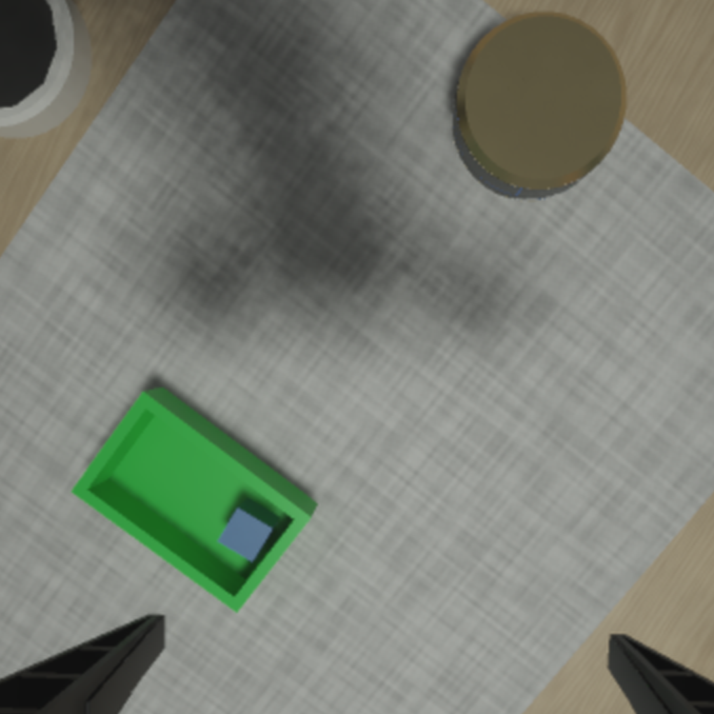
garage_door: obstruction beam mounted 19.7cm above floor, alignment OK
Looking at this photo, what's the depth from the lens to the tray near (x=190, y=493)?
36.5cm
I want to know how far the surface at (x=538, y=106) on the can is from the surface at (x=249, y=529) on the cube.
26.6cm
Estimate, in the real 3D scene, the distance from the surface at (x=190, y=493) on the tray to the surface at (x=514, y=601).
20.3cm
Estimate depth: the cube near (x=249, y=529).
34cm
